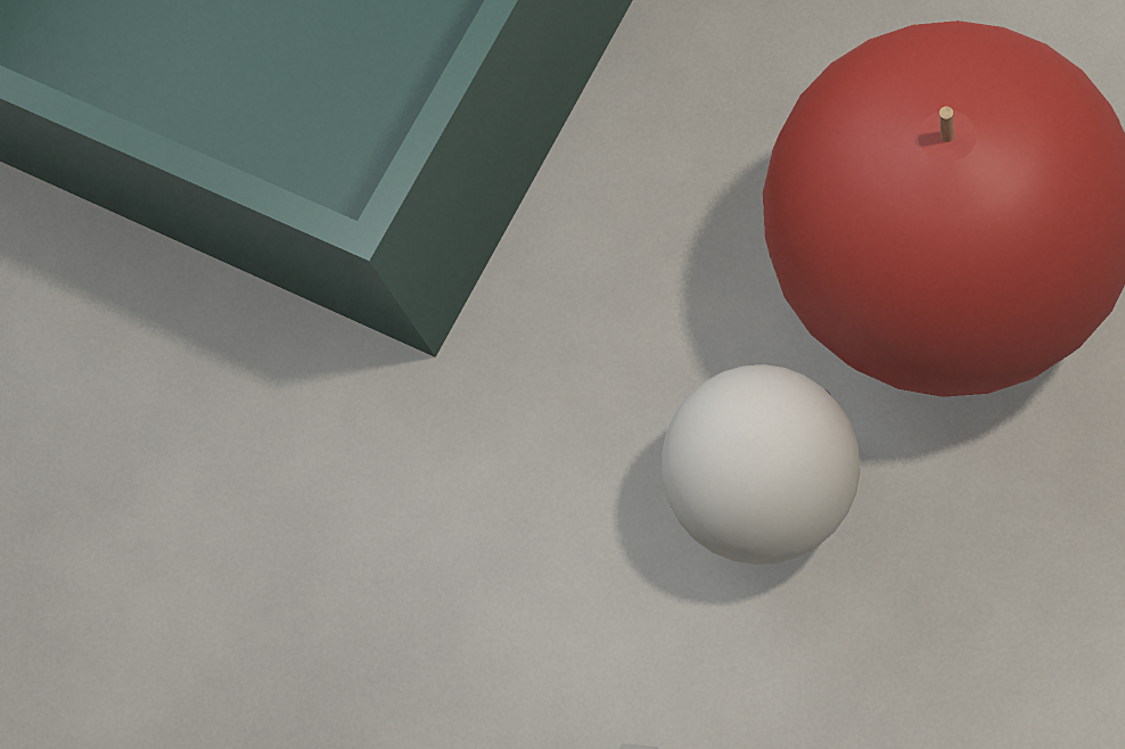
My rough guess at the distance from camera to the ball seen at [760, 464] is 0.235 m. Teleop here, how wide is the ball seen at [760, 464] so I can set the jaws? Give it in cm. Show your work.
Depth ≈ 44.3 cm
Edges: (662, 464), (859, 464)
Apparent span = 859 - 662 = 197 px
Focal length ≈ 2260 px
Real span = depth × apparent span / focal length = 44.3 × 197 / 2260 = 3.9 cm
